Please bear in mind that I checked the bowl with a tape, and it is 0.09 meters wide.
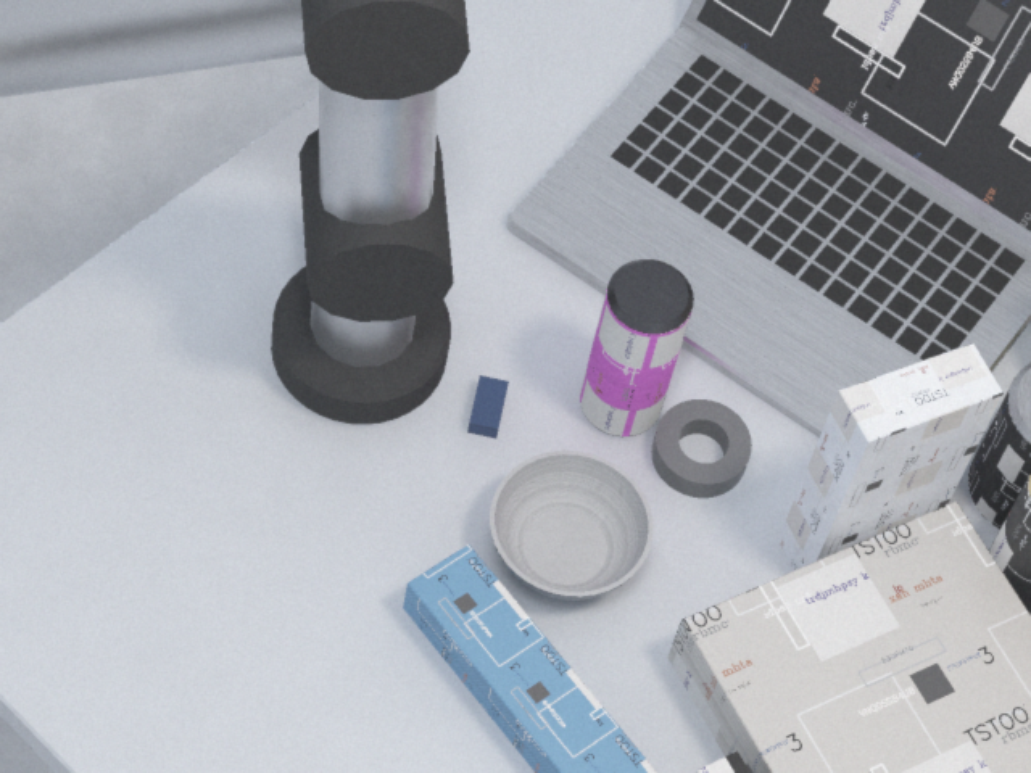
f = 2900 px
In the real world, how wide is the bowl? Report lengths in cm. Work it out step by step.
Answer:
True span = 9.0 cm (your figure)
No estimate is needed, so the answer is 9.0 cm.
